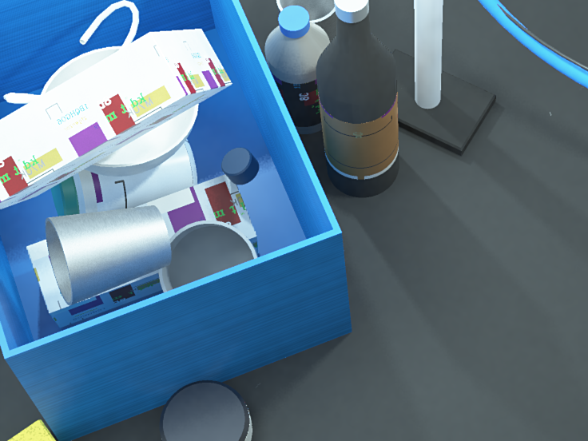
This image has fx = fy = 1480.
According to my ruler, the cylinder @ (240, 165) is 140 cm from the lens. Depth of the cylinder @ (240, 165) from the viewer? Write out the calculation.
Depth = 140.0 cm, as given
No estimate is needed, so the answer is 140.0 cm.
